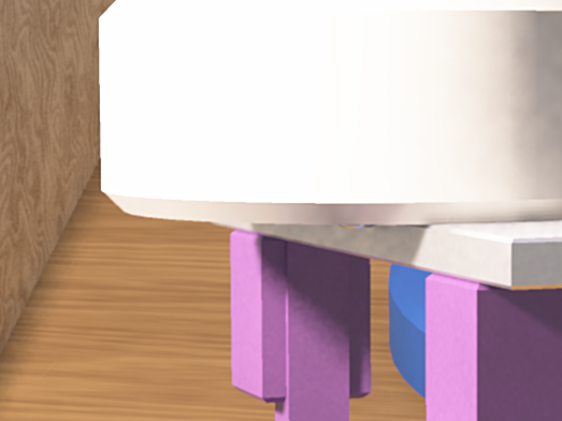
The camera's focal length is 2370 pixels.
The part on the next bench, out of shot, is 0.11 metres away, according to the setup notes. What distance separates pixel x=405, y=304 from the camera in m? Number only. 0.849
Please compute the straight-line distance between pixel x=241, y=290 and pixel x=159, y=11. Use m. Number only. 0.082
